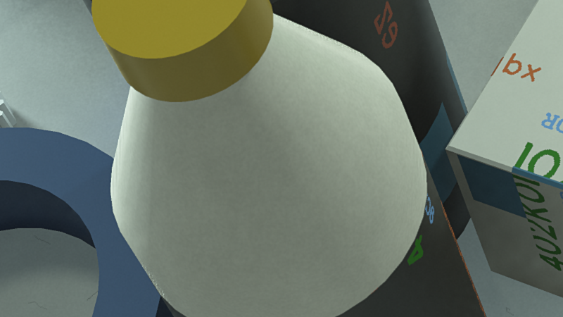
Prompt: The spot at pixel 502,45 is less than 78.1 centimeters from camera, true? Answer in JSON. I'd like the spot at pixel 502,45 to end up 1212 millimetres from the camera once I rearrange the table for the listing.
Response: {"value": true}

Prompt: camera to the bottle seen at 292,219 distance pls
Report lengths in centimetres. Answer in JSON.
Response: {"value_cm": 38.1}

